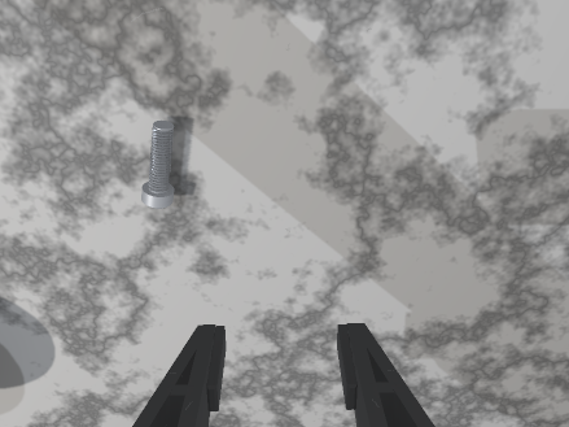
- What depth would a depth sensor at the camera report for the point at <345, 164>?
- 24cm
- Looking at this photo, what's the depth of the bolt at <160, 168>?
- 23.1cm
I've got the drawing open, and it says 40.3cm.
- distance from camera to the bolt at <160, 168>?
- 40.3cm
